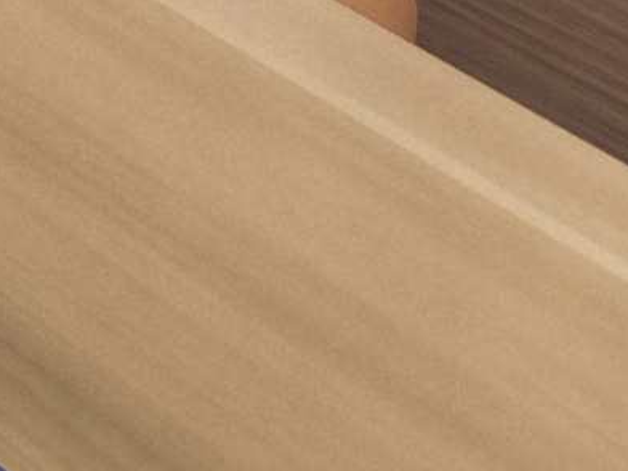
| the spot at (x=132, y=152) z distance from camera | 20.6 cm |
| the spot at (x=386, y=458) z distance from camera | 20.6 cm |
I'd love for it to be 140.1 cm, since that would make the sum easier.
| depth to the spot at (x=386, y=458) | 20.6 cm |
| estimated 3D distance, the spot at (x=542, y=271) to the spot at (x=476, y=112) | 1.7 cm |
